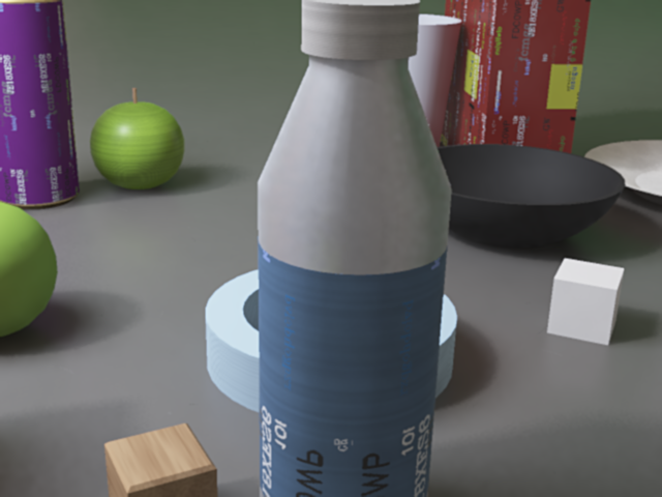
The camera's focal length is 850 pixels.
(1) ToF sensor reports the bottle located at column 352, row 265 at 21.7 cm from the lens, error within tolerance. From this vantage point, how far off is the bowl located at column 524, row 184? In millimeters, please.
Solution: 578
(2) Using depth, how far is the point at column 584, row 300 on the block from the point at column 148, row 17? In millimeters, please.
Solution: 1381
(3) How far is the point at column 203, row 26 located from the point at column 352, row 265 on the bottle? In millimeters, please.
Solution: 1358
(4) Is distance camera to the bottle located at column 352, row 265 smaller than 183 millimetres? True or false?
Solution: false
